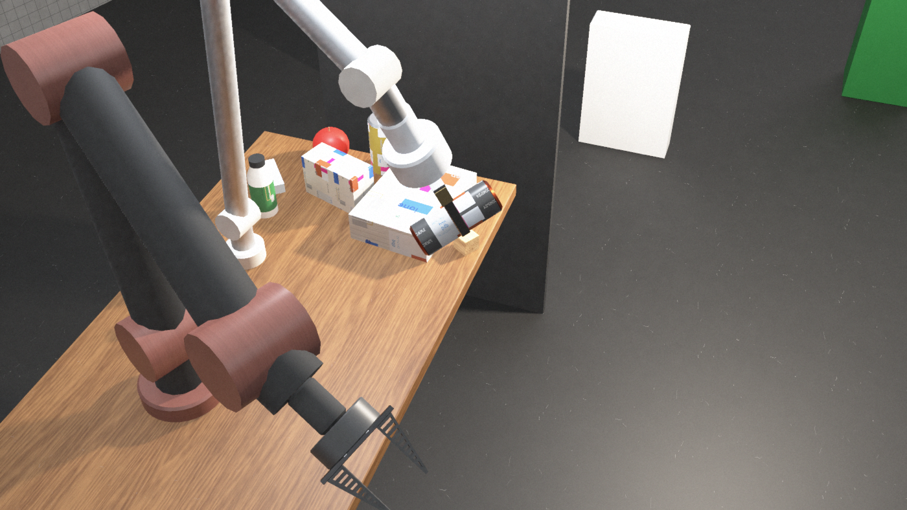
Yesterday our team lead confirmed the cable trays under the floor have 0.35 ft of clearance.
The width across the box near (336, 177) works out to 0.5 ft.
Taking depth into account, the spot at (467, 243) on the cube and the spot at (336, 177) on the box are 0.9 ft apart.
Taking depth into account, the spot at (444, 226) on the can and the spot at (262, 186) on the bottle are 1.7 ft apart.
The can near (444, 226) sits 4.4 ft from the camera.
